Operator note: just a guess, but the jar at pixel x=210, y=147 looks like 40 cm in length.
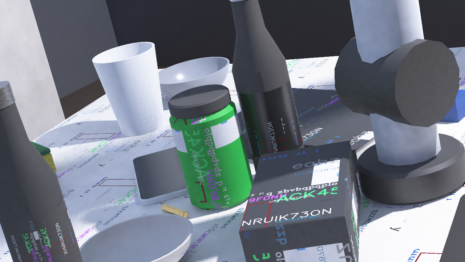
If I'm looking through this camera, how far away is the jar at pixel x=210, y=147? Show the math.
Real size ≈ 13.7 cm
Endpoints: (195, 87), (226, 208)
Size in pixels = √((226 - 195)² + (208 - 87)²) = 125 px
Focal length ≈ 980 px
Depth = focal length × real size / size in pixels = 980 × 13.7 / 125 = 107.4 cm
